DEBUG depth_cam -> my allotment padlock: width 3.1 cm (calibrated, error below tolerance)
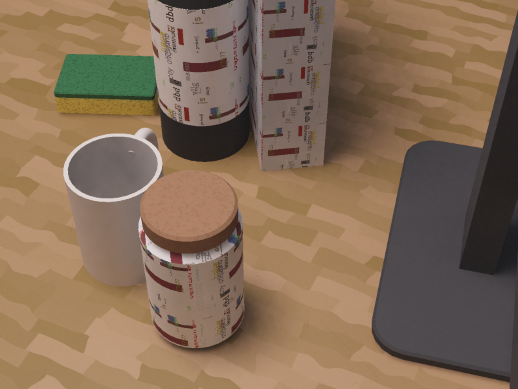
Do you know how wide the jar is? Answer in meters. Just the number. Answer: 0.063
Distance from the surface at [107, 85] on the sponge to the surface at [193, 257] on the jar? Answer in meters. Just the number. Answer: 0.283
